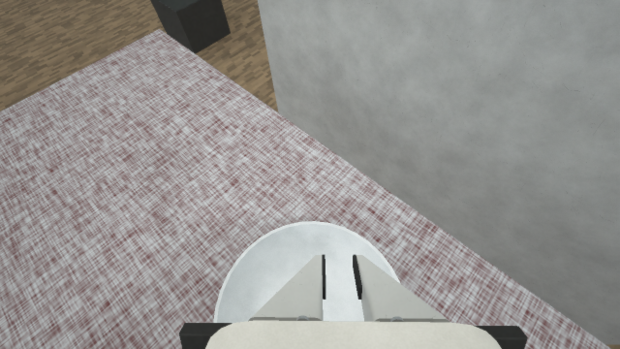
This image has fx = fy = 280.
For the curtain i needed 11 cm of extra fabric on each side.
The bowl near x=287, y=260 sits 29.2 cm from the camera.
